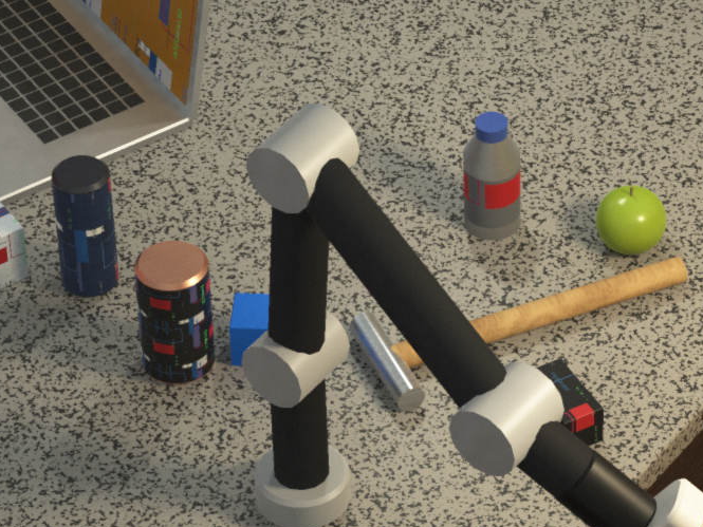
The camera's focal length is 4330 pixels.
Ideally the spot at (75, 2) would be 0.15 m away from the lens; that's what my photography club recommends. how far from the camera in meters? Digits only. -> 4.29
